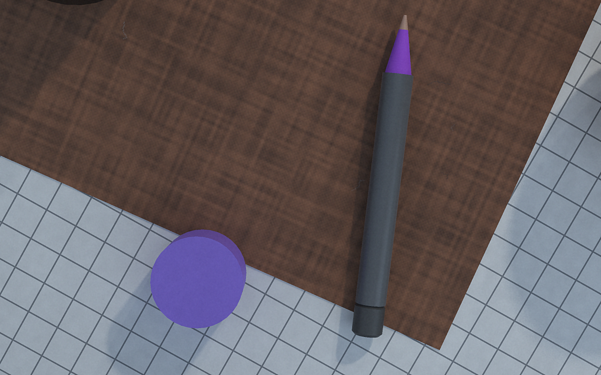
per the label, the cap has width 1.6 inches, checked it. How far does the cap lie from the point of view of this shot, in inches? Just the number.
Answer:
16.2
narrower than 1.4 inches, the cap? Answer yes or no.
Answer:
No.
